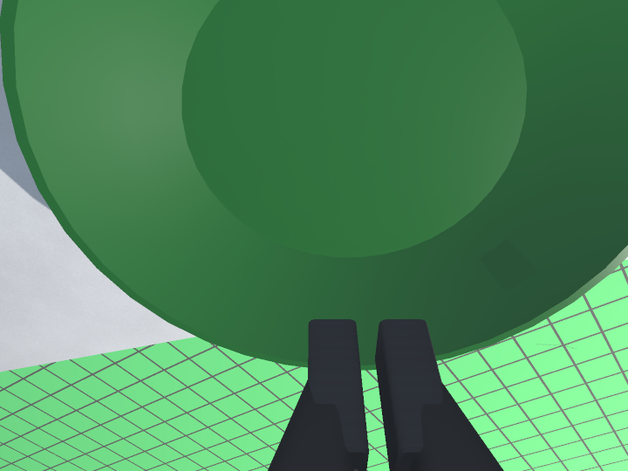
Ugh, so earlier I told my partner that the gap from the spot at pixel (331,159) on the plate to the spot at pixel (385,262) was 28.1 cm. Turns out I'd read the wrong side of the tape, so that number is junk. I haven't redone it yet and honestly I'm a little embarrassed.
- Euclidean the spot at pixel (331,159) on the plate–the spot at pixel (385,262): 4.4 cm.
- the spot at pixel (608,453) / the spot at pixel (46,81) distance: 29.7 cm.
